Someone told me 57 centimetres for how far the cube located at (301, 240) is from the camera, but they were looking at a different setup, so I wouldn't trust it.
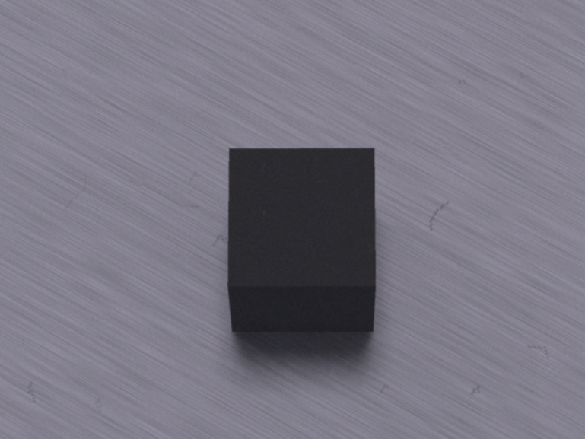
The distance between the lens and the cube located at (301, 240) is 69 centimetres.
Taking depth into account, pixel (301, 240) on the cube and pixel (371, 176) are 2 centimetres apart.
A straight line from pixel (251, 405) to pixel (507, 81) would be 11 centimetres long.
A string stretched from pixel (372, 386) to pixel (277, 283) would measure 4 centimetres.
